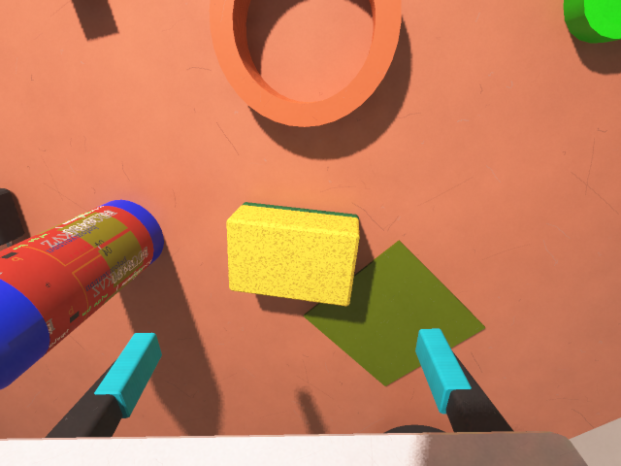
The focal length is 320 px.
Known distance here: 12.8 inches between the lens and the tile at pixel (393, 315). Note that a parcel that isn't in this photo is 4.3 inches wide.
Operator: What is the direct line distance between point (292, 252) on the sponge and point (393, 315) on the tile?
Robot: Roughly 5.3 inches.
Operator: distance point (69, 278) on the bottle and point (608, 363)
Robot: Roughly 19.1 inches.
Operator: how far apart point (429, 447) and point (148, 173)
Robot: Roughly 11.9 inches.
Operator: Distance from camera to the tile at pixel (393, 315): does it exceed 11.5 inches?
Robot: Yes.
